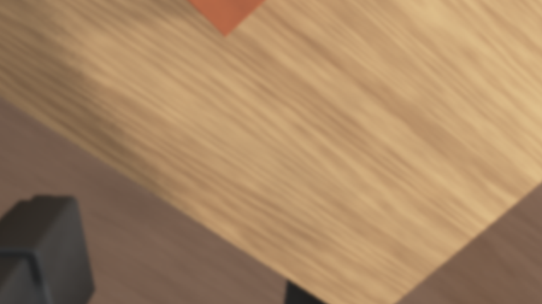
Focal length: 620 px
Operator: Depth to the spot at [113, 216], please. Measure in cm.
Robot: 138.9
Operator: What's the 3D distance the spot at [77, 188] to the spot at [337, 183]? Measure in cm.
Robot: 102.7
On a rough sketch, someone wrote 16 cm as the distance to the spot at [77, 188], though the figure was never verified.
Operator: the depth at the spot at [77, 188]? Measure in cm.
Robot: 136.2
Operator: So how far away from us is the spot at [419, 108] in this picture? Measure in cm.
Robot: 40.6
